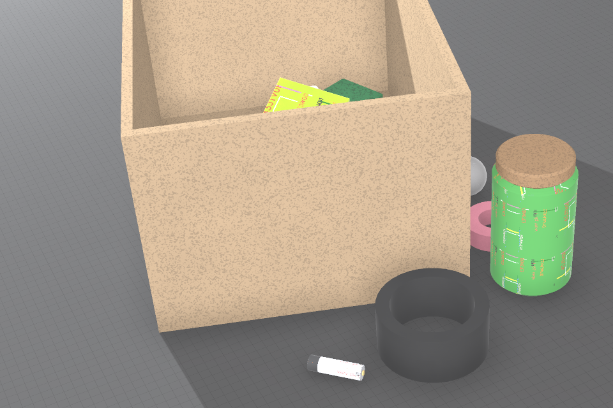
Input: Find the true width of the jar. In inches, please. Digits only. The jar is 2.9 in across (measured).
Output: 2.9
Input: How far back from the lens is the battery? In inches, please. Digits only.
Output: 40.1
